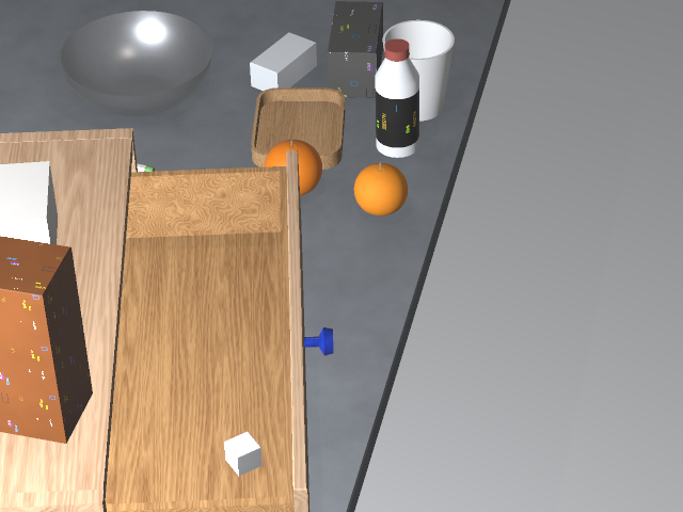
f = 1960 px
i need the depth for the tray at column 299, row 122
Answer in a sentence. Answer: The distance from the camera to the tray at column 299, row 122 is 2.48 m.
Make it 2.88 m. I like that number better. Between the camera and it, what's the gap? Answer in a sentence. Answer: The scene depth at the tray at column 299, row 122 is 2.48 m.
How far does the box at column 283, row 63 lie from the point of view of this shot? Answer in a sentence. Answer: The distance from the camera to the box at column 283, row 63 is 2.52 m.
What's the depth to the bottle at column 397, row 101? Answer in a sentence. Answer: The scene depth at the bottle at column 397, row 101 is 2.37 m.
